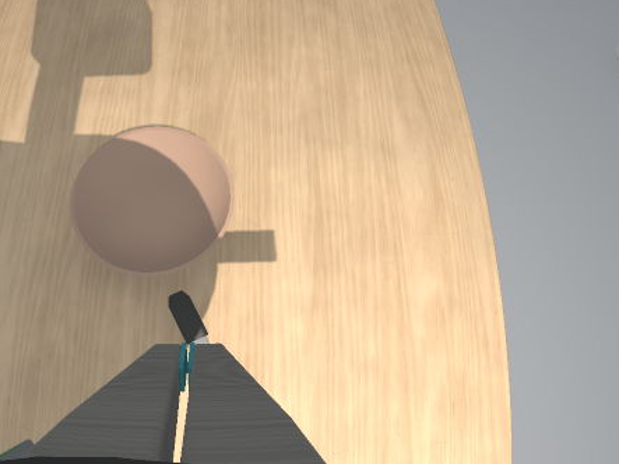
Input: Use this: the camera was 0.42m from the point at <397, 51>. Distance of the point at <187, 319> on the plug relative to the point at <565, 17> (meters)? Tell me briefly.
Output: Straight line: 2m.
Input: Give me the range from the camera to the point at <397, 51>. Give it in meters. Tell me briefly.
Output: The camera is 0.42m from the point at <397, 51>.
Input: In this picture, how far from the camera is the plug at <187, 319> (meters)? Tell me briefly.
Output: The depth is 0.3m.
